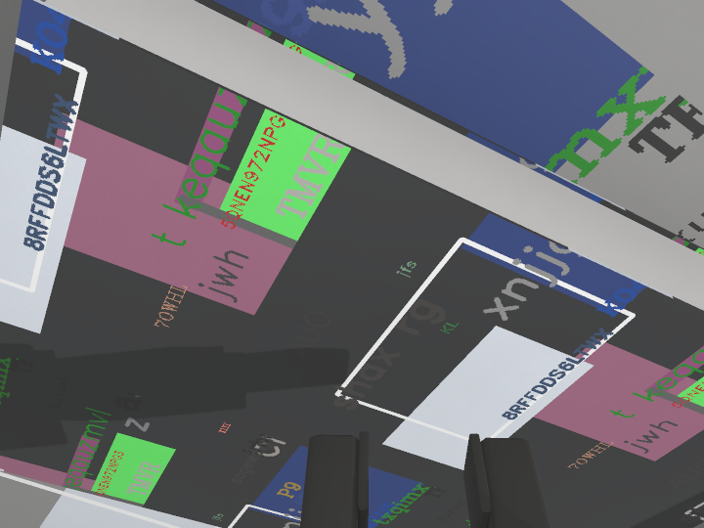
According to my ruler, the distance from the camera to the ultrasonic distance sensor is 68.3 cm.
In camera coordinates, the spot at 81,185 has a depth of 12.2 cm.
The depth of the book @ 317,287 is 13.8 cm.
